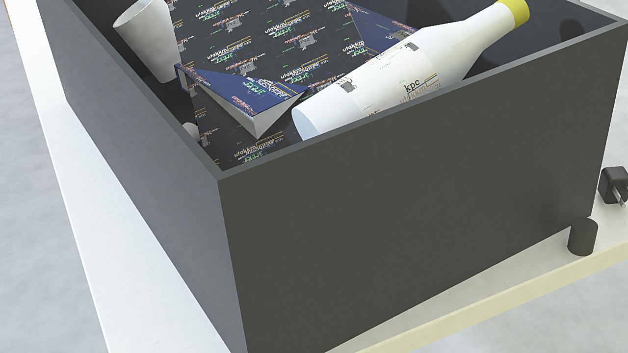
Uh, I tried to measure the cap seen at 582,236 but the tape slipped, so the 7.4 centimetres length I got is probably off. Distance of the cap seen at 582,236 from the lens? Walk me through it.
Physical size ~ 3.8 cm
Endpoints: (578, 255), (586, 218)
Size in the image = sqrt((586 - 578)**2 + (255 - 218)**2) = 38 px
Focal length ~ 720 px
Distance from the camera = focal length * physical size / size in the image = 720 * 3.8 / 38 = 72.0 cm
